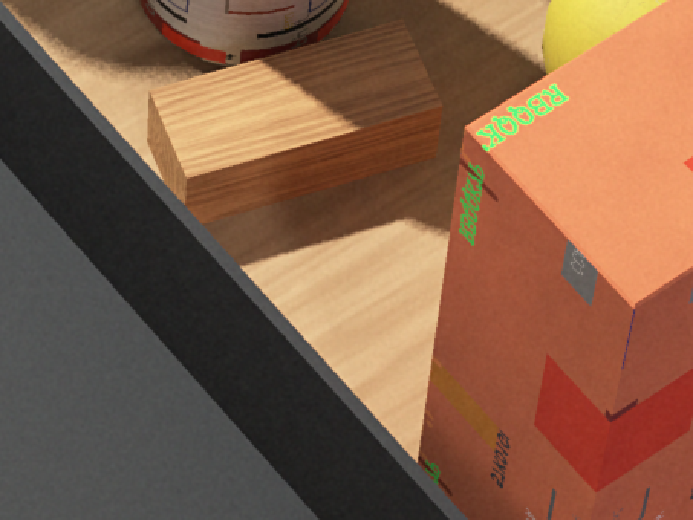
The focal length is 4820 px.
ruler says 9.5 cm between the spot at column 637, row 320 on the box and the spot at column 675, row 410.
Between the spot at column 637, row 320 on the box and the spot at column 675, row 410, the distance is 9.5 cm.
